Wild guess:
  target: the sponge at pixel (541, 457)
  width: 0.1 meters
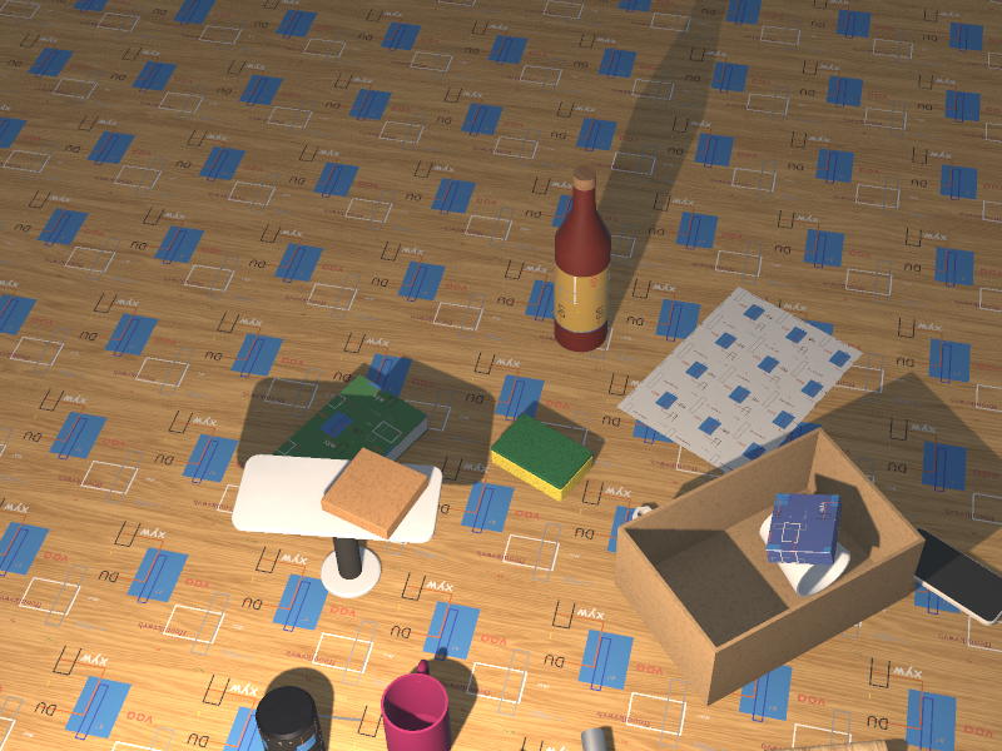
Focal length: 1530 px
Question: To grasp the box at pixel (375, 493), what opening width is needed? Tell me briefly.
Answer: Close to 0.09 meters.

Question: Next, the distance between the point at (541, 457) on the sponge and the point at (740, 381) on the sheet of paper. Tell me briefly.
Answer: About 0.32 meters apart.

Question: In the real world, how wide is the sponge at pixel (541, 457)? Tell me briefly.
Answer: My estimate is 0.08 meters.

